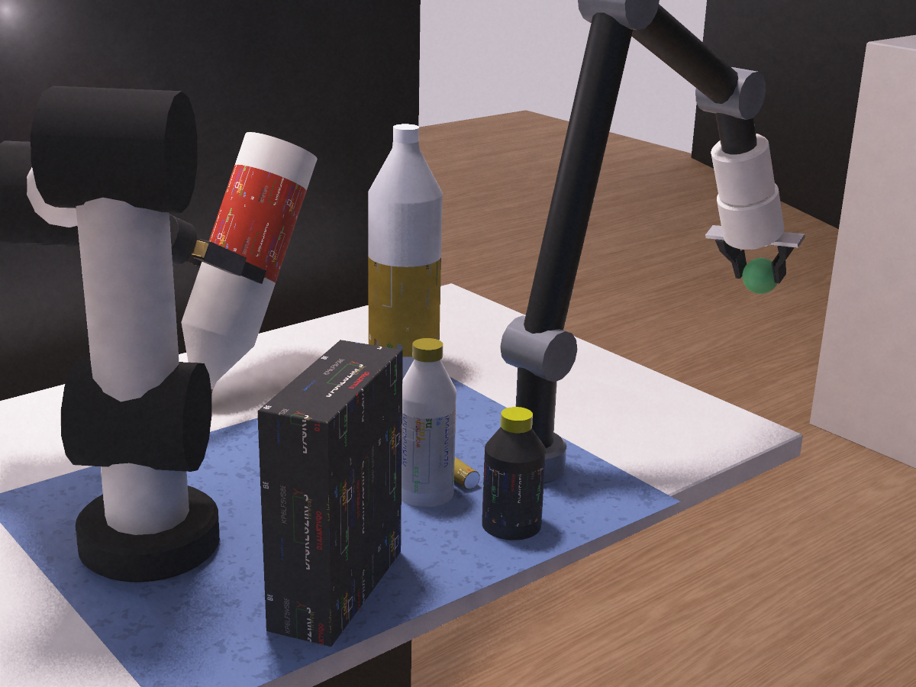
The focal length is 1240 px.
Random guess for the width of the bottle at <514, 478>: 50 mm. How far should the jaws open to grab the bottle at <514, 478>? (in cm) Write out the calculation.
Depth ≈ 117.9 cm
Edge pixels: (484, 472), (543, 475)
Apparent size = √((543 - 484)² + (475 - 472)²) = 59 px
Real size = depth × apparent size / focal length = 117.9 × 59 / 1240 = 5.6 cm
